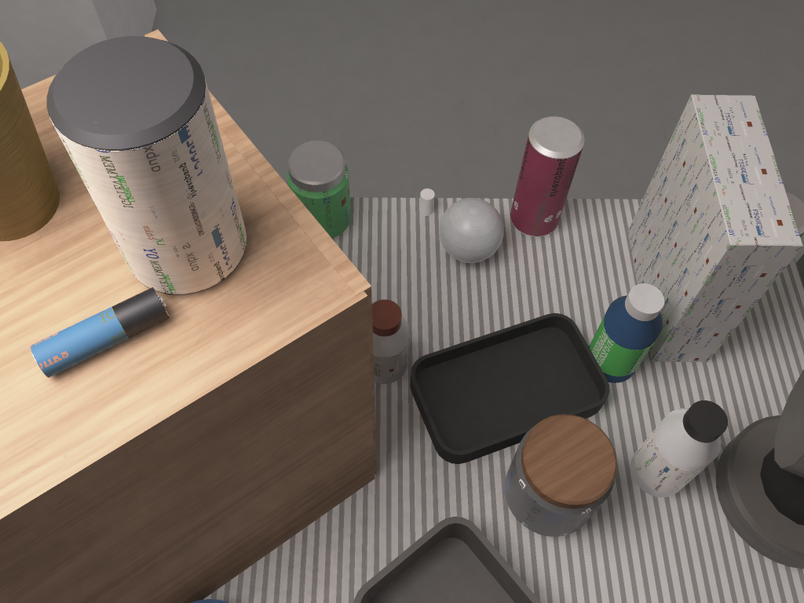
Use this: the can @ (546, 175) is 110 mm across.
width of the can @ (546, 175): 110 mm.
